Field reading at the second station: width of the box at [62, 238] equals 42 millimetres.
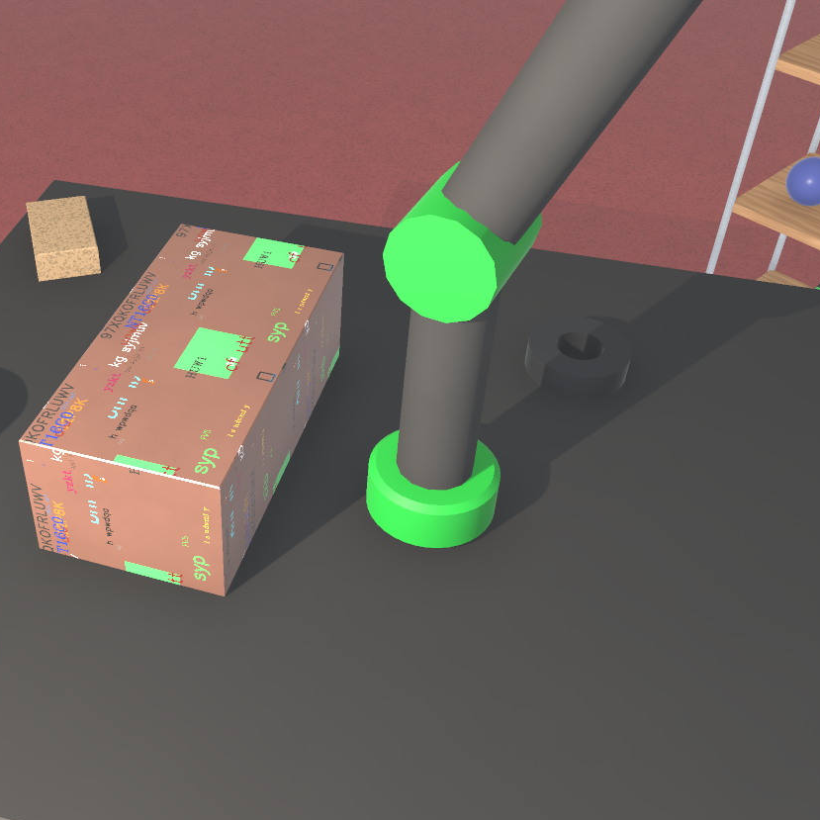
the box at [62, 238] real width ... 42 millimetres
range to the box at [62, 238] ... 791 millimetres
